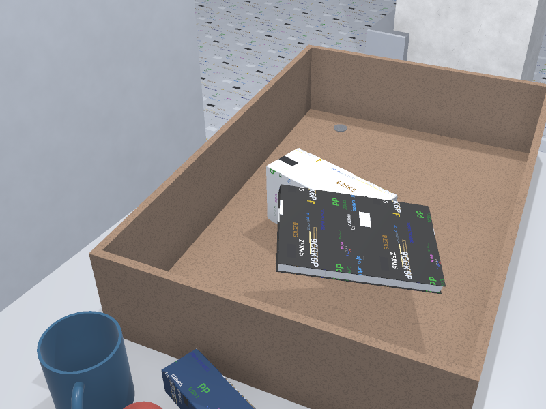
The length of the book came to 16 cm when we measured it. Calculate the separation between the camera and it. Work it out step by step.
True size = 16.0 cm (as stated)
Edge pixels: (277, 227), (437, 249)
Size in the image = √((437 - 277)² + (249 - 227)²) = 162 px
Focal length ≈ 650 px
Depth = focal length · true size / size in the image = 650 · 16.0 / 162 = 64.2 cm
